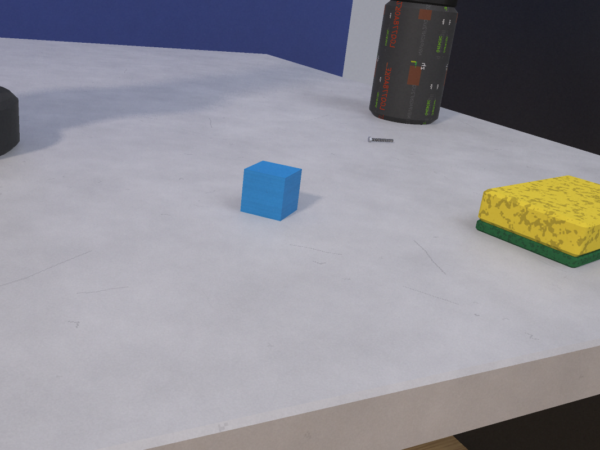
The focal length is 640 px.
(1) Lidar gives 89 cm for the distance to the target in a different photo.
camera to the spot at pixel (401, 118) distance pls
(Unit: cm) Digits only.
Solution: 69.3
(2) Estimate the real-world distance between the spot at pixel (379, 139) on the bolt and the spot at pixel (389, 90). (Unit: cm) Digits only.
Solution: 12.4
